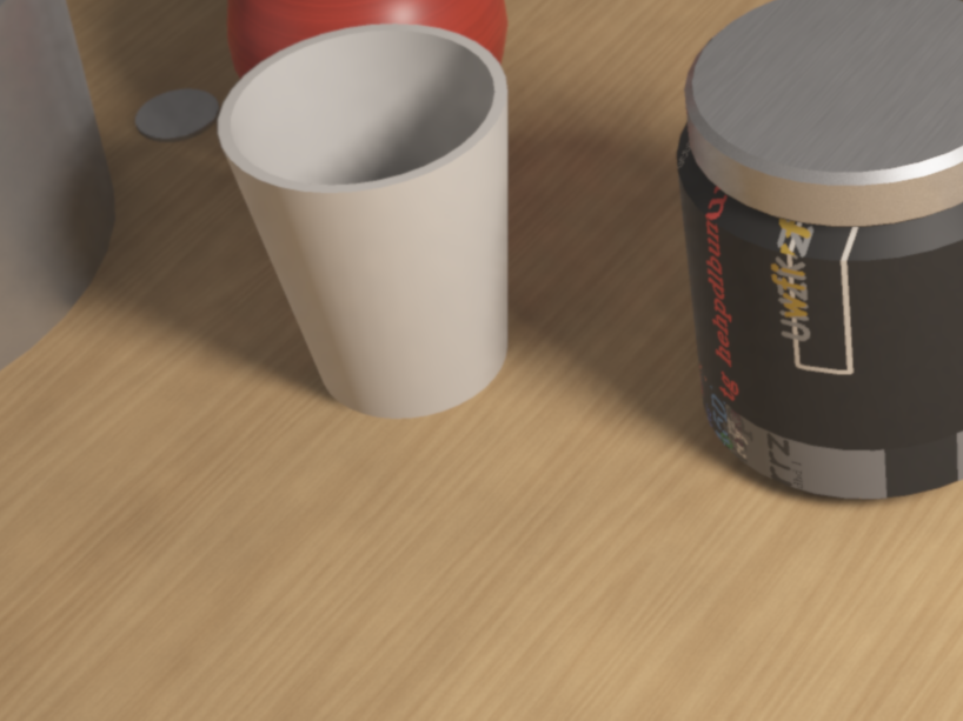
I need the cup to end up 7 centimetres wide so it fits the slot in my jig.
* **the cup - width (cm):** 6.1
